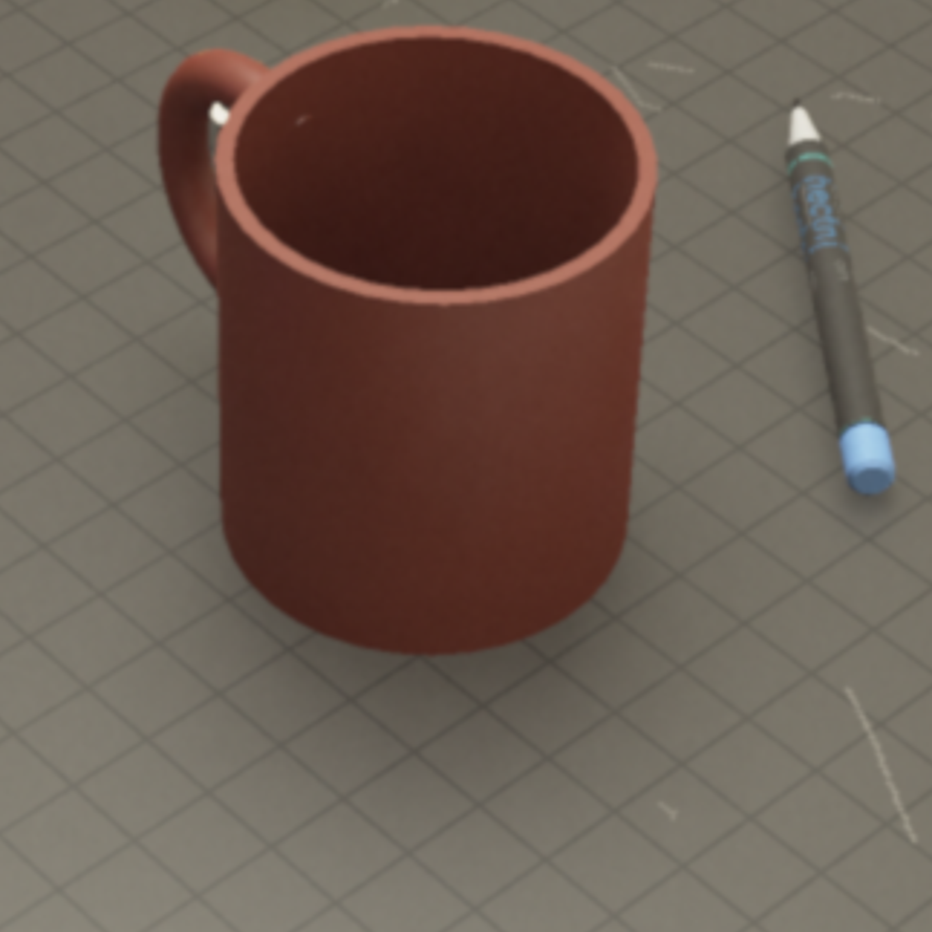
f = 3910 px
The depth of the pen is 758 millimetres.
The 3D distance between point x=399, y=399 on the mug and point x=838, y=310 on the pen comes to 132 millimetres.
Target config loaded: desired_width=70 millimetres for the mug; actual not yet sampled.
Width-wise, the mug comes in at 74 millimetres.
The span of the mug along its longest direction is 112 millimetres.
